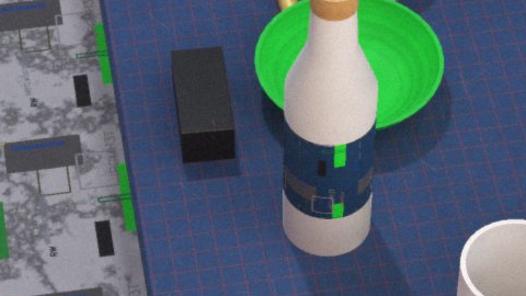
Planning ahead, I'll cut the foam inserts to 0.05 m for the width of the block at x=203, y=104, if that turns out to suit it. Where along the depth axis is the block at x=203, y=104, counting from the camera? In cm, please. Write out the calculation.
True span ~ 3.8 cm
Opposite edges: (175, 108), (230, 101)
Span in pixels = sqrt((230 - 175)**2 + (108 - 101)**2) = 55 px
Focal length ~ 2310 px
Depth = focal length * true span / span in pixels = 2310 * 3.8 / 55 = 159.6 cm
